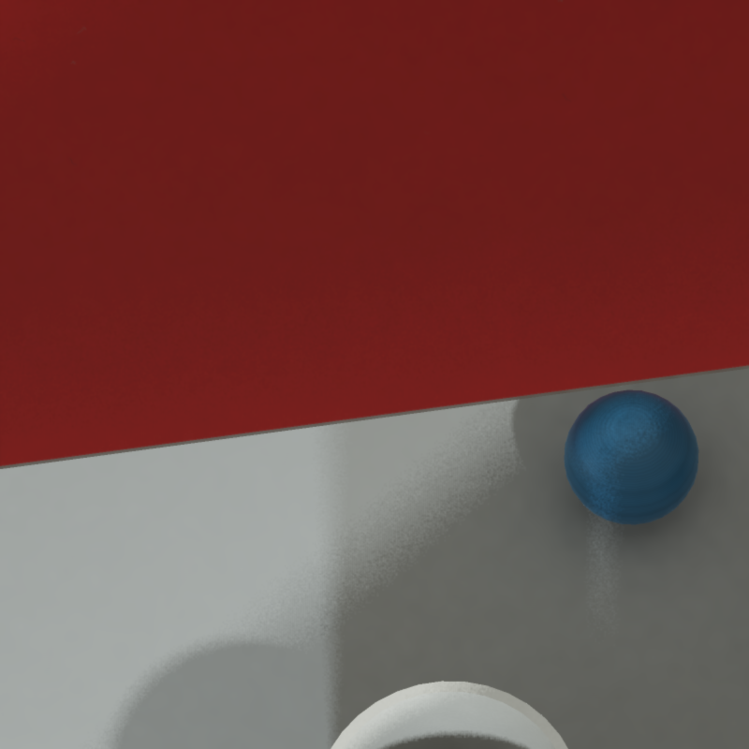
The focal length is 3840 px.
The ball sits 111.4 centimeters from the camera.
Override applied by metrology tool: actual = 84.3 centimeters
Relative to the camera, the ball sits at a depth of 84.3 centimeters.
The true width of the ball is 2.9 centimeters.
